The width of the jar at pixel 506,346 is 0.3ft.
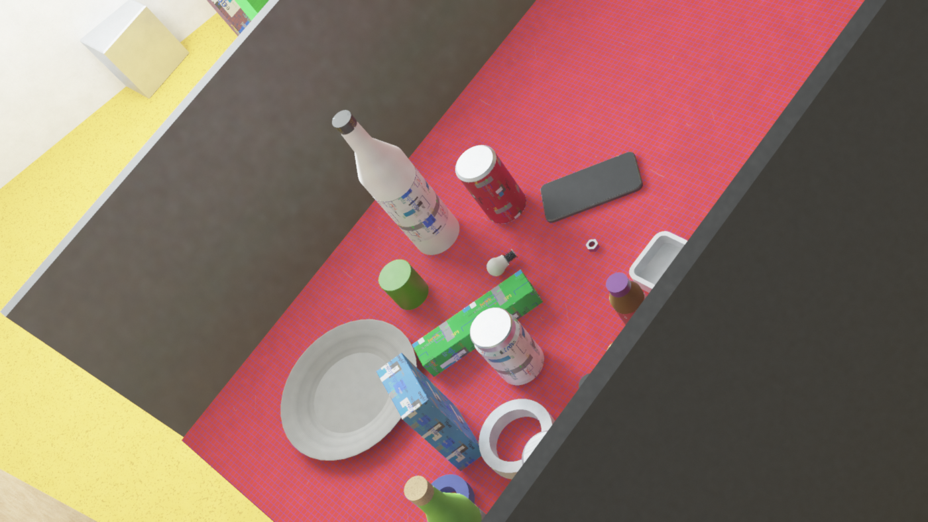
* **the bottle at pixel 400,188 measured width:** 0.3ft
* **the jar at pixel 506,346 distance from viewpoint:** 7.3ft
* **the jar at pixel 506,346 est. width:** 0.3ft
